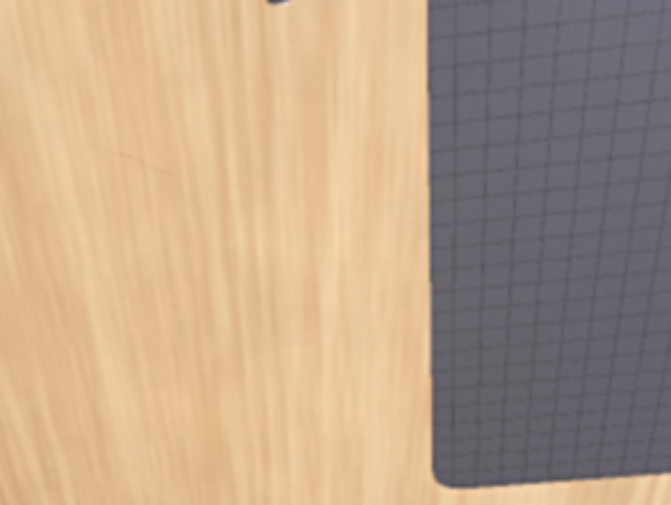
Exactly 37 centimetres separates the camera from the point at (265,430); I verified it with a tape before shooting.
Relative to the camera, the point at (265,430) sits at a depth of 37 centimetres.
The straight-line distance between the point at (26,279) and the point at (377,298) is 12 centimetres.
